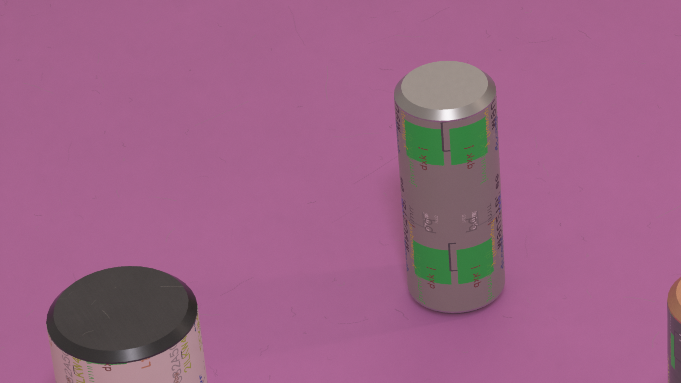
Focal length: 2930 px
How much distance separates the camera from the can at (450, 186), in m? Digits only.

1.52

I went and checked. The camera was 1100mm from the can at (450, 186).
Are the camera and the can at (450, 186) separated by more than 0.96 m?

Yep.

